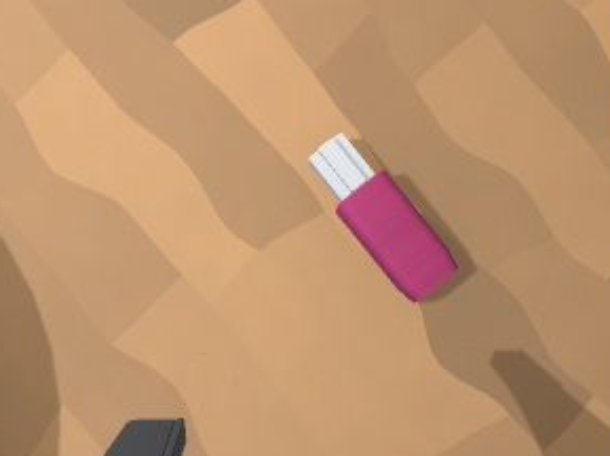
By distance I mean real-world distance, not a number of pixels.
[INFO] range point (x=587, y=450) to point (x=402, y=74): 0.12 m
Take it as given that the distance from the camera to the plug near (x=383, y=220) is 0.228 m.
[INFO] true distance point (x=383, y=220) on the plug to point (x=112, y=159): 0.079 m
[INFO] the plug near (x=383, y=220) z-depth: 0.228 m
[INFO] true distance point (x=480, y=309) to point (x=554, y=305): 0.022 m
